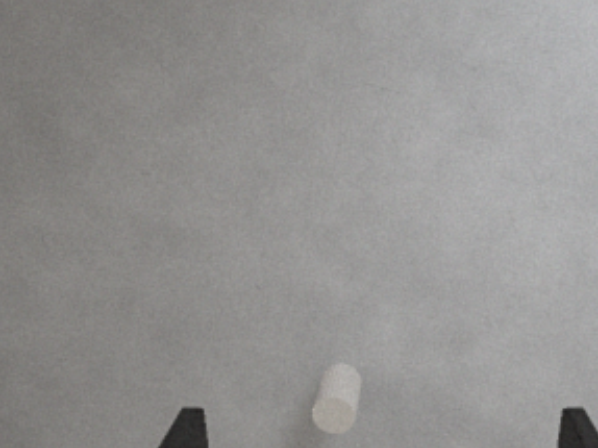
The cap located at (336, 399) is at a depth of 257 mm.
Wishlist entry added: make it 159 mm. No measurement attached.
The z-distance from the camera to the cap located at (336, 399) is 257 mm.
